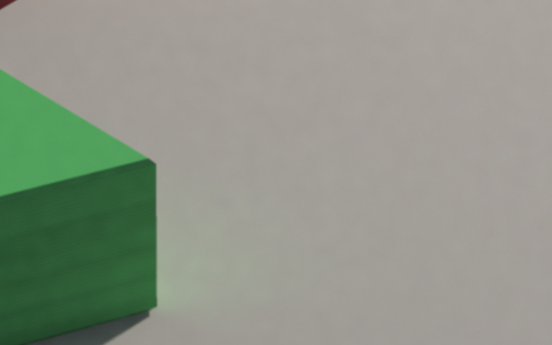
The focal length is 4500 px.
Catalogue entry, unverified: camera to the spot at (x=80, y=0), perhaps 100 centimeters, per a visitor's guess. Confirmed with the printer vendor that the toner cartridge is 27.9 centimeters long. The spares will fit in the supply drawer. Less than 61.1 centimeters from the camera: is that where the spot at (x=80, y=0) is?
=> no
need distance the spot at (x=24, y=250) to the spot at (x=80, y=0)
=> 14.1 centimeters
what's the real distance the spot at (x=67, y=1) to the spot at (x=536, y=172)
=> 10.7 centimeters
